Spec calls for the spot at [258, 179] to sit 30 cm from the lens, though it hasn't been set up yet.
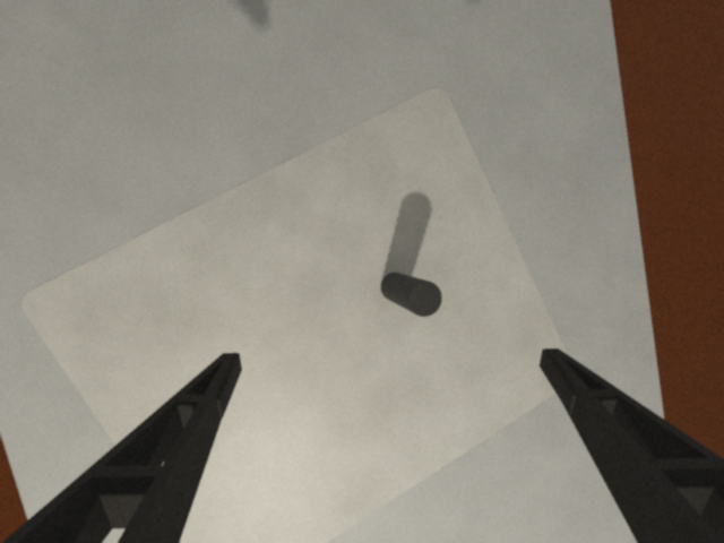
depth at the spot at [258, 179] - 33 cm
